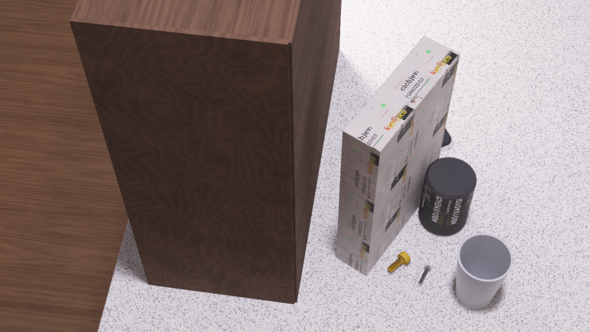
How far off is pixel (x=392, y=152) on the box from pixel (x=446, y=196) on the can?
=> Going straight from pixel (x=446, y=196) on the can to pixel (x=392, y=152) on the box covers 19.5 cm.
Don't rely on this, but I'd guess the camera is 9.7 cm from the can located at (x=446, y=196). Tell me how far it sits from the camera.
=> The range from the camera to the can located at (x=446, y=196) is 133.7 cm.
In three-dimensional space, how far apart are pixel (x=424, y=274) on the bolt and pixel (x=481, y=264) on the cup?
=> The 3D distance between pixel (x=424, y=274) on the bolt and pixel (x=481, y=264) on the cup comes to 8.4 cm.
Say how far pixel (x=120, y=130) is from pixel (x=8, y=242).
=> Going straight from pixel (x=120, y=130) to pixel (x=8, y=242) covers 122.8 cm.
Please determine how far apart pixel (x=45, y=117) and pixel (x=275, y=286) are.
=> Pixel (x=45, y=117) and pixel (x=275, y=286) are 125.6 cm apart.
